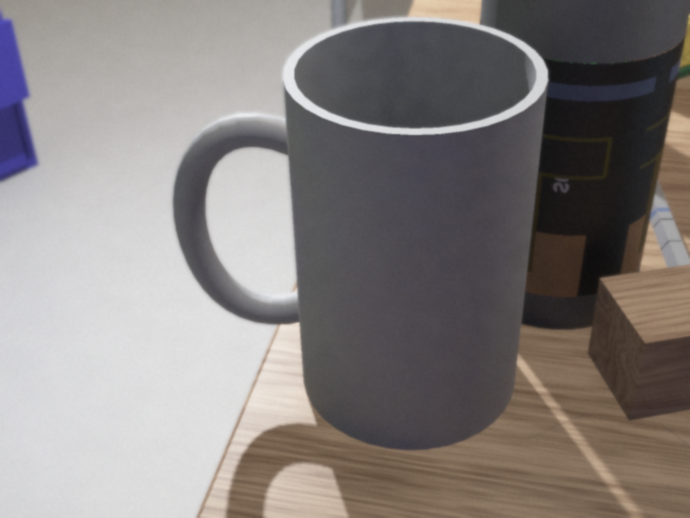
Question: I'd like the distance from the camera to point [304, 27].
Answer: 2416mm

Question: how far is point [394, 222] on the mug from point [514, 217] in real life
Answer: 35mm

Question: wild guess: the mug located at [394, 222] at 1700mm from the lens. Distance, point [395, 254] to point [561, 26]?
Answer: 85mm

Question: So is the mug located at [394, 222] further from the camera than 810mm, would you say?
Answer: nope

